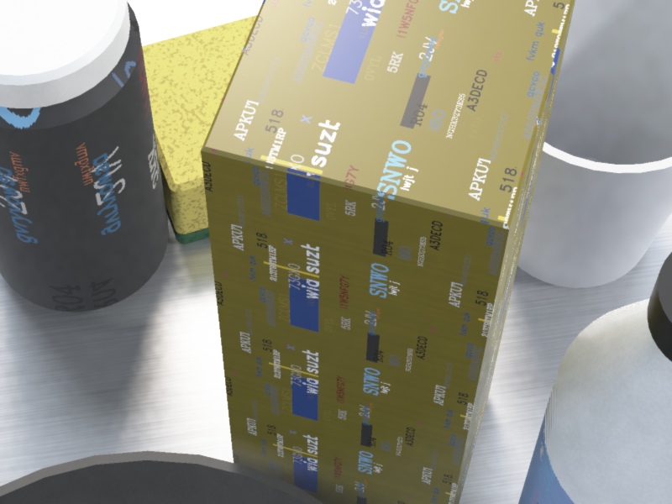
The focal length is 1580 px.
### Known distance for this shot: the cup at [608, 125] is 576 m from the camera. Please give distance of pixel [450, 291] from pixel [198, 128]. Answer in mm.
Approx. 219 mm

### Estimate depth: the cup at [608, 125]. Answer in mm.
That 576 m doesn't fit this picture. I'd estimate 576 mm.

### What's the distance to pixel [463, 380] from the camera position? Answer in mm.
Approx. 390 mm

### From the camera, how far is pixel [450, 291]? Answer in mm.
Approx. 355 mm

